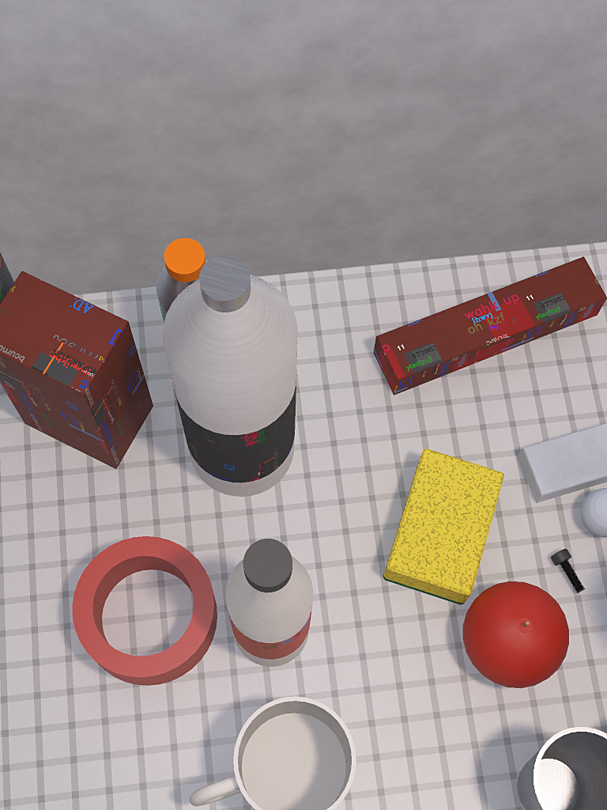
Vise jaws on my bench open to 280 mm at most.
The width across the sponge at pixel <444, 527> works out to 68 mm.
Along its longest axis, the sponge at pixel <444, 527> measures 109 mm.
